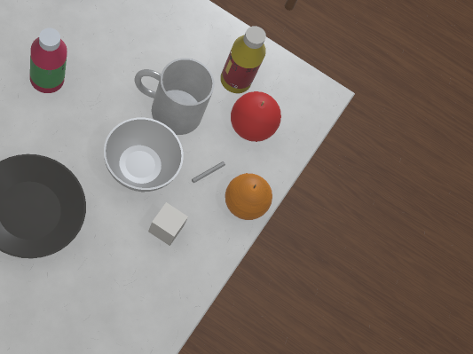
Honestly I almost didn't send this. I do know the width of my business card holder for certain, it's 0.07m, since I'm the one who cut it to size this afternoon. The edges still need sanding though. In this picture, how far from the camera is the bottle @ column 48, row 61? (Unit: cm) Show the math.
Actual span ≈ 5.1 cm
Edge pixels: (30, 60), (66, 60)
Apparent span = 66 - 30 = 36 px
Focal length ≈ 890 px
Depth = focal length × actual span / apparent span = 890 × 5.1 / 36 = 126.1 cm
